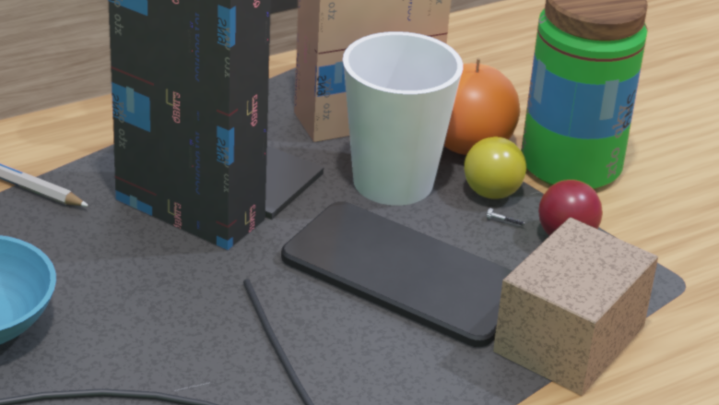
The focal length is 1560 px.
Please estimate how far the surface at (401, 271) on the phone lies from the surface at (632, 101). 19.5 cm.
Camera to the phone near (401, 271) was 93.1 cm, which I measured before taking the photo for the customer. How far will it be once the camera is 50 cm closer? 43.1 cm.
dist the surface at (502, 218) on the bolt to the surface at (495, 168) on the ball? 3.2 cm.
